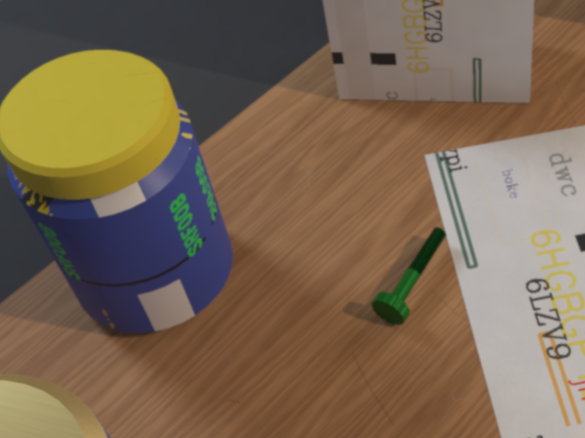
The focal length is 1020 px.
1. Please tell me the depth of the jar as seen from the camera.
The camera is 32.7 cm from the jar.
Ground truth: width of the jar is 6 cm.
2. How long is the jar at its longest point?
10.4 cm.
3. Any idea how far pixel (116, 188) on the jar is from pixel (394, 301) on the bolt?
10.9 cm
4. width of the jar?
6 cm wide.
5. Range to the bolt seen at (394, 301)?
The camera is 37.9 cm from the bolt seen at (394, 301).
